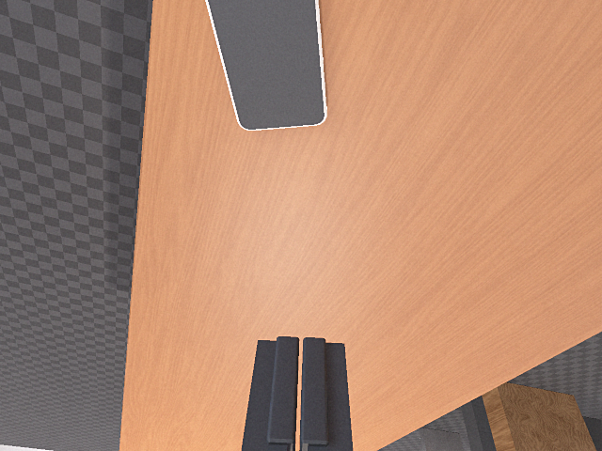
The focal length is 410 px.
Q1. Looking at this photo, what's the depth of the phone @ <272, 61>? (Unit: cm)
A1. 29.3 centimetres.

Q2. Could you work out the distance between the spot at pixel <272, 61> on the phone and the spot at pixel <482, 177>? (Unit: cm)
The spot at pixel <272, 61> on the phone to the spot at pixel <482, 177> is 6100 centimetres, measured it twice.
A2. About 21.7 centimetres, going by the photo. Is 6100 centimetres a typo?

